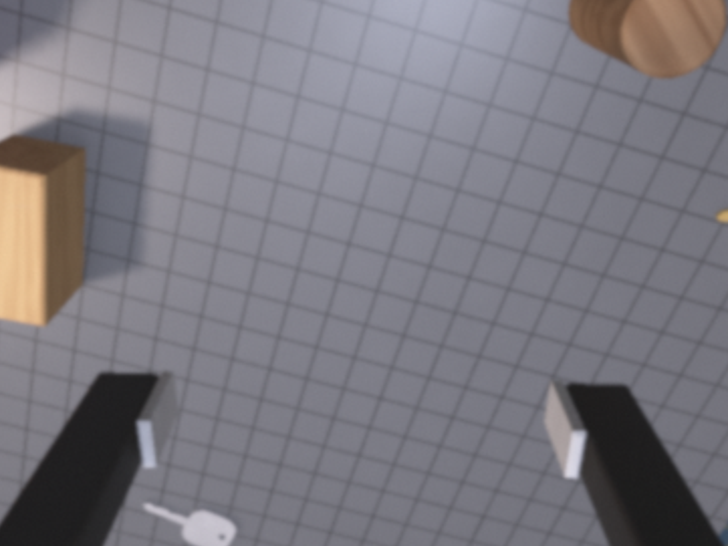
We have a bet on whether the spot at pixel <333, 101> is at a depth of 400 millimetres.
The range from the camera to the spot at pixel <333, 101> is 295 millimetres.
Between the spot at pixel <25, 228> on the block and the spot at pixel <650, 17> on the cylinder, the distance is 239 millimetres.
